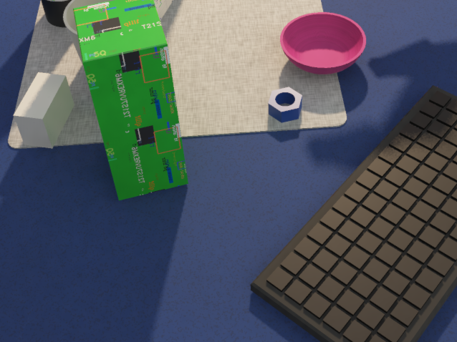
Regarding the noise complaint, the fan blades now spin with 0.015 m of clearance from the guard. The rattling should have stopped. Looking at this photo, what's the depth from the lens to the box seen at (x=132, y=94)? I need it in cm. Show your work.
Real size ≈ 6.8 cm
Edge pixels: (93, 104), (173, 88)
Size in pixels = sqrt((173 - 93)^2 + (104 - 88)^2) = 82 px
Focal length ≈ 730 px
Distance from the camera = focal length * real size / size in pixels = 730 * 6.8 / 82 = 60.5 cm
